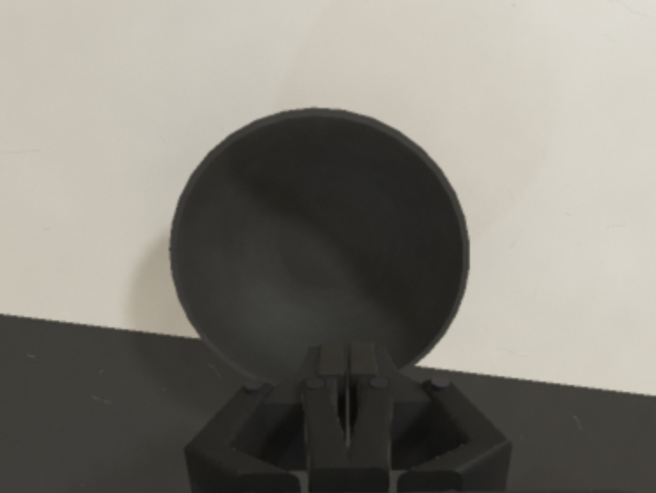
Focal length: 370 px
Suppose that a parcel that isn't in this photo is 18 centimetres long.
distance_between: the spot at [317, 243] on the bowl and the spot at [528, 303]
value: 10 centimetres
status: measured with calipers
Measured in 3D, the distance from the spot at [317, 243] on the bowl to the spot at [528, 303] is 10 centimetres.
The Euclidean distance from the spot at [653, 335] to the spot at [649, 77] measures 11 centimetres.
